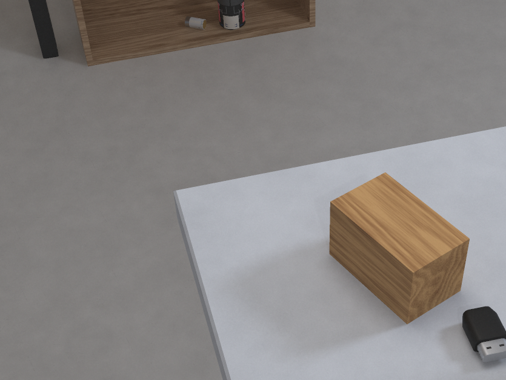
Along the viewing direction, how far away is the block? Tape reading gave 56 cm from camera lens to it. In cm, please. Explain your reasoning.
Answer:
Depth = 56.0 cm (as stated)
There's nothing to calculate: the depth is 56.0 cm.
